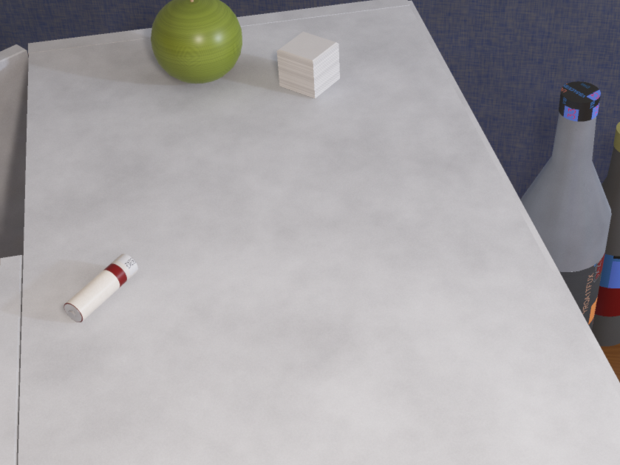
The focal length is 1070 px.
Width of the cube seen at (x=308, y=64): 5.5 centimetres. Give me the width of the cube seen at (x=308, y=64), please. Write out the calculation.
Actual span ≈ 5.5 cm (from the question)
Answer: 5.5 cm
